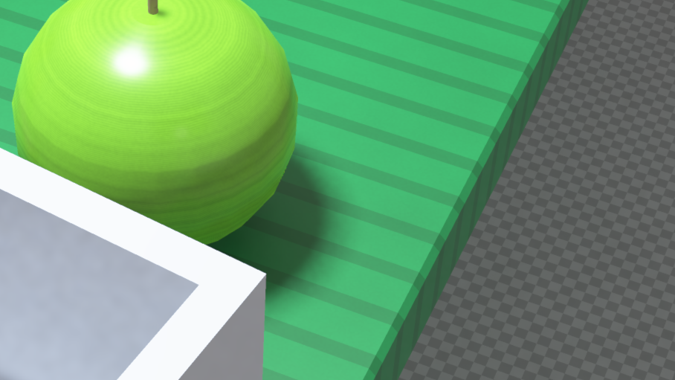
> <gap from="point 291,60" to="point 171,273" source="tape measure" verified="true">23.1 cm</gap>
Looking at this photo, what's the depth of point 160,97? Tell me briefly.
Seen from the camera, point 160,97 lies at a depth of 52.7 cm.
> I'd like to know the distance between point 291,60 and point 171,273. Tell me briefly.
A string stretched from point 291,60 to point 171,273 would measure 23.1 cm.
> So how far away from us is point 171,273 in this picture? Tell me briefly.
The distance from the camera to point 171,273 is 45 cm.
